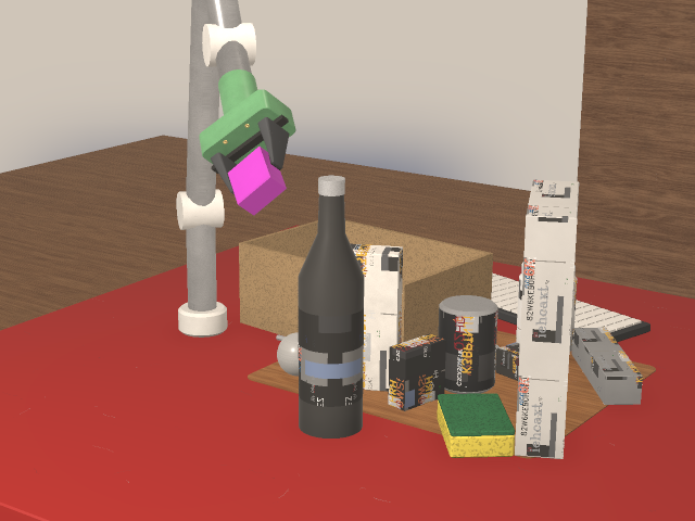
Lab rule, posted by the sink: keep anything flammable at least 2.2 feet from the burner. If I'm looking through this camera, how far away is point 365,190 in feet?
21.9 feet from the camera.

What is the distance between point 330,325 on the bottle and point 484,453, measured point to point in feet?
Approximately 0.7 feet.

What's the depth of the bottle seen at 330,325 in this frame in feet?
Close to 5 feet.

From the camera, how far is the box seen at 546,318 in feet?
I'd estimate 4.8 feet.

